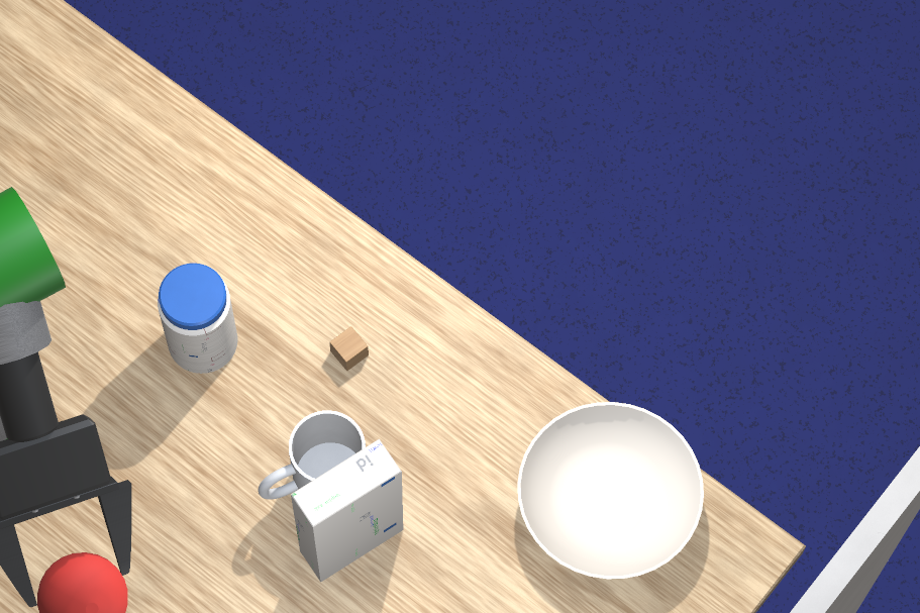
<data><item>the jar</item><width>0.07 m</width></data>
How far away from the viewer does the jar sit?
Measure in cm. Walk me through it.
Actual span = 7.0 cm (from the question)
Edges: (162, 326), (232, 309)
Span in the image = √((232 − 162)² + (326 − 309)²) = 72 px
Focal length ≈ 2590 px
Depth = focal length × actual span / span in the image = 2590 × 7.0 / 72 = 251.8 cm
